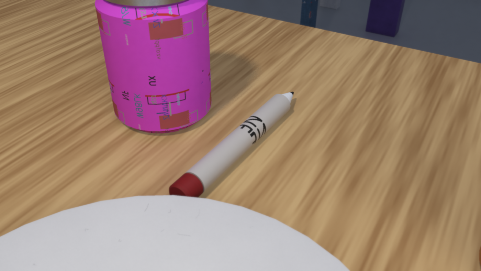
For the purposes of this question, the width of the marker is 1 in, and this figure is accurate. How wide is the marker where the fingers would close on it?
The stated value is 1 in.

